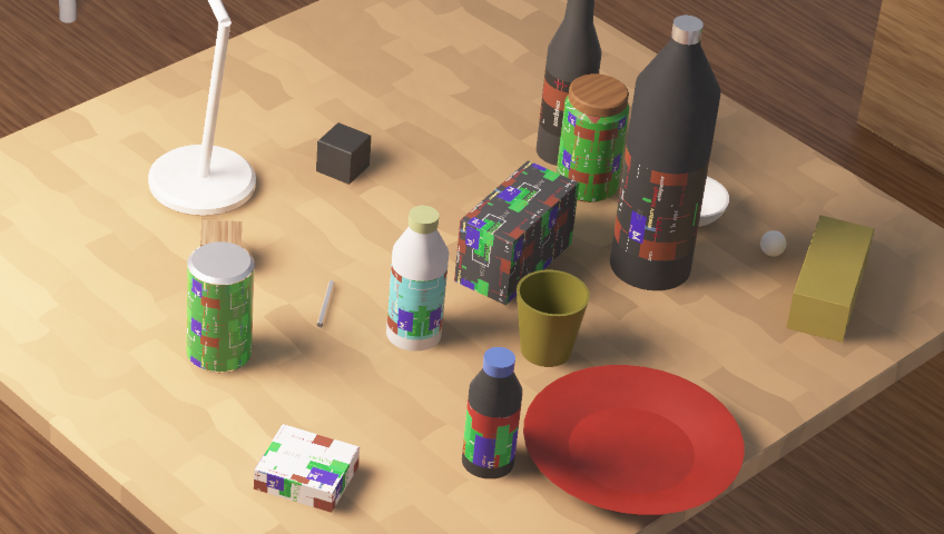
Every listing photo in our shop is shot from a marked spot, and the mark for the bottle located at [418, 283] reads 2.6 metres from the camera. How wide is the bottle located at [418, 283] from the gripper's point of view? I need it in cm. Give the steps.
Distance ≈ 260.0 cm, as given
Opposite edges: (391, 276), (446, 280)
Size in the image = sqrt((446 - 391)^2 + (280 - 276)^2) = 55 px
Focal length ≈ 2580 px
Actual size = distance * size in the image / focal length = 260.0 * 55 / 2580 = 5.5 cm
